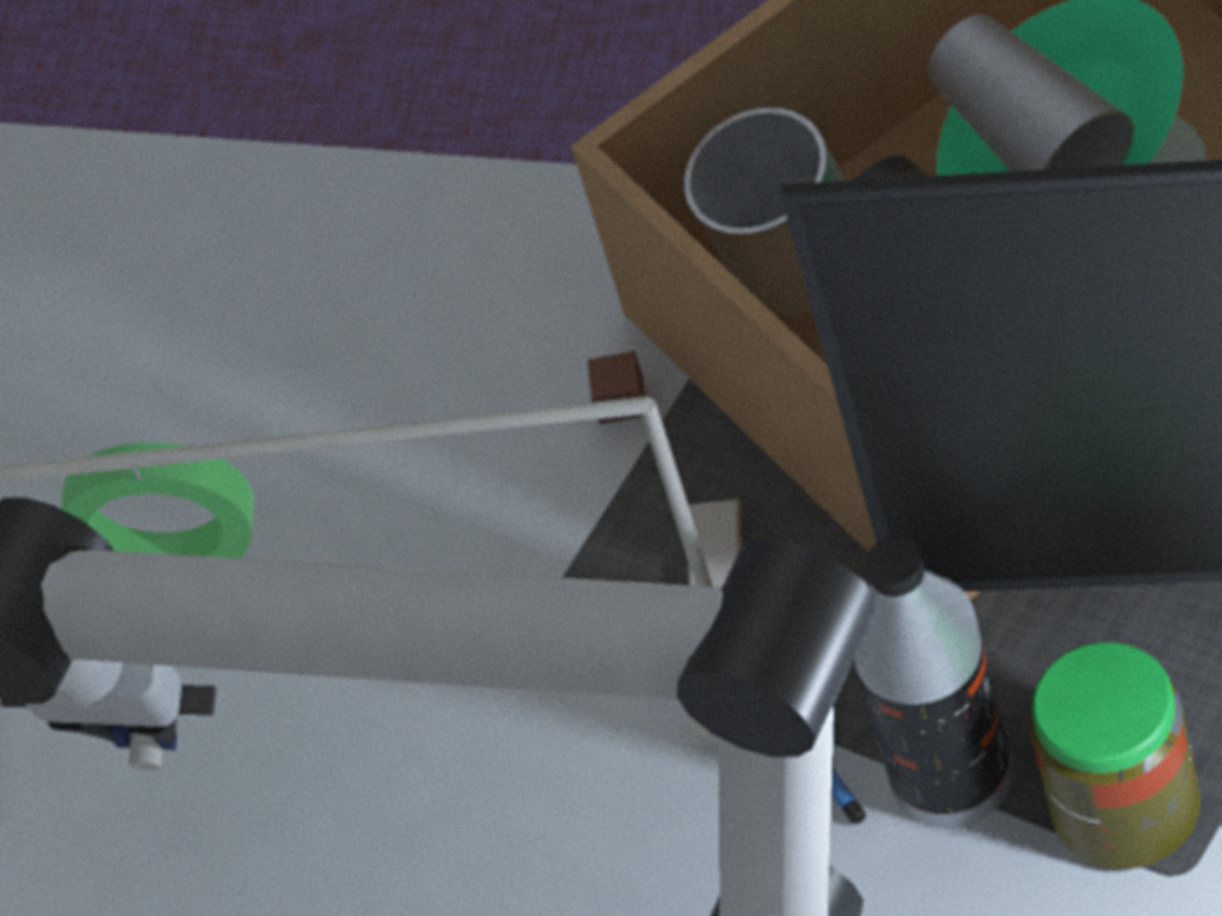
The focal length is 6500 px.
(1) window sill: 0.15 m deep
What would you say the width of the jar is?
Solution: 0.08 m.
